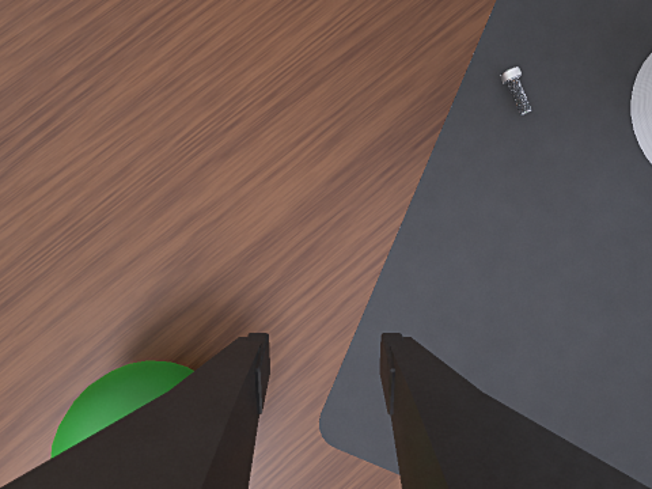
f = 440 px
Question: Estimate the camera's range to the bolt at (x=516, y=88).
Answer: 224 mm

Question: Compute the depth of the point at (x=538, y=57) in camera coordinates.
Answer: 233 mm

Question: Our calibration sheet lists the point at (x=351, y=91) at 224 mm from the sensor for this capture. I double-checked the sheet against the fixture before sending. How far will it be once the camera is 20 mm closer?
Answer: 204 mm

